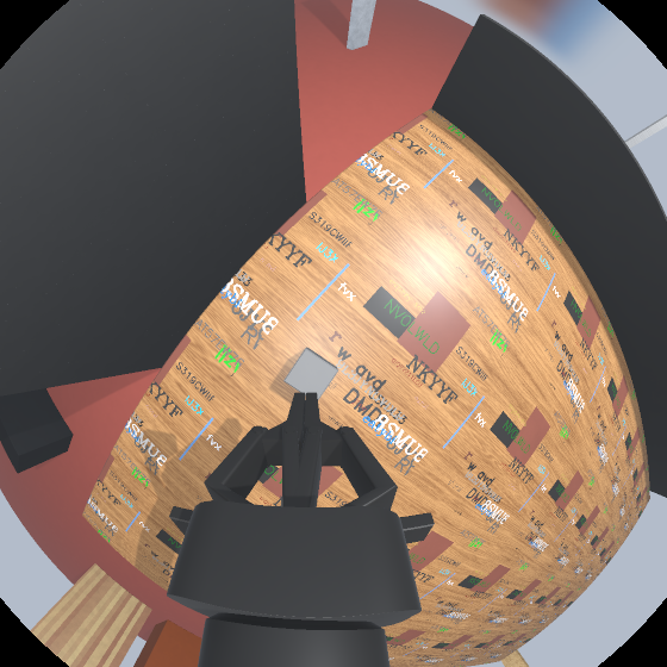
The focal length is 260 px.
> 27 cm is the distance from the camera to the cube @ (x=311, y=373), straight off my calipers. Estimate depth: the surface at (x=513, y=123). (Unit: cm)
26.8 cm.
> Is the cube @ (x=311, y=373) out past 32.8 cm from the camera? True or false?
False.
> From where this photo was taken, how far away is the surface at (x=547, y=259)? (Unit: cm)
33.7 cm.
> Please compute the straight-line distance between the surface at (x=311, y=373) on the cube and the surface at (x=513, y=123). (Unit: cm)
51 cm.
